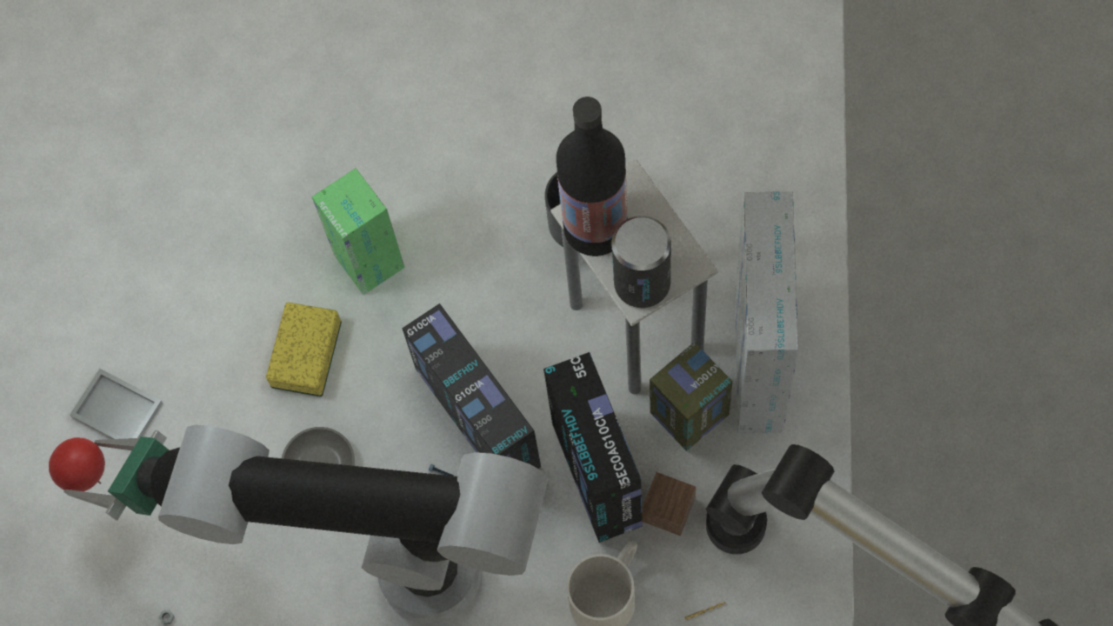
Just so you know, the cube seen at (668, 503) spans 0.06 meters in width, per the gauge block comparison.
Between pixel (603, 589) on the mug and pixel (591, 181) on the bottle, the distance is 0.63 meters.
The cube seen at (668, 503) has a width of 0.06 meters.
